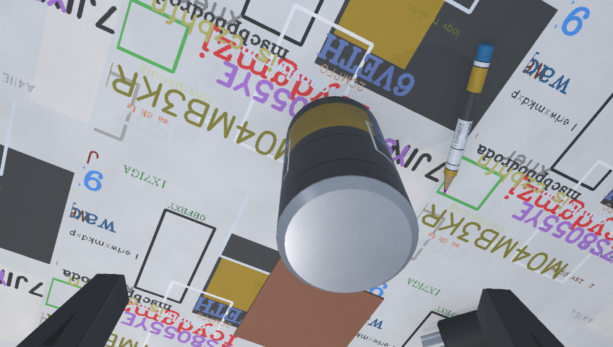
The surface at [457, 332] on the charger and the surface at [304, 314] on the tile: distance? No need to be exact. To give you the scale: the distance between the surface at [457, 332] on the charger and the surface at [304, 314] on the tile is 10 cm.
10 cm
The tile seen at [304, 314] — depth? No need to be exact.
29 cm
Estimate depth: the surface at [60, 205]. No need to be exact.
26 cm
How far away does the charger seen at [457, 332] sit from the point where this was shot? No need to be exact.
28 cm
